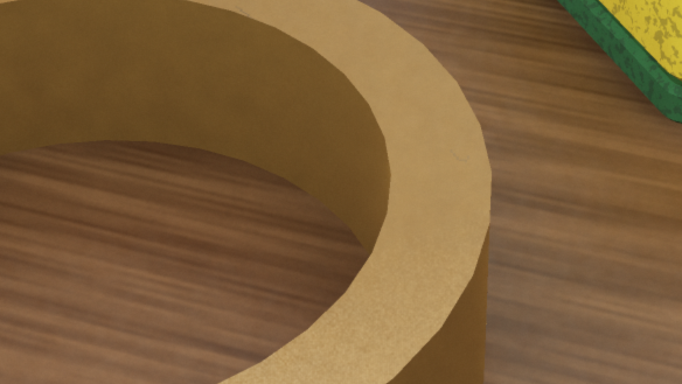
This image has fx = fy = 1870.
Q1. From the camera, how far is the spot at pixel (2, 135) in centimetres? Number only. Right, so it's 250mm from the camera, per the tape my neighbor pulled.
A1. 25

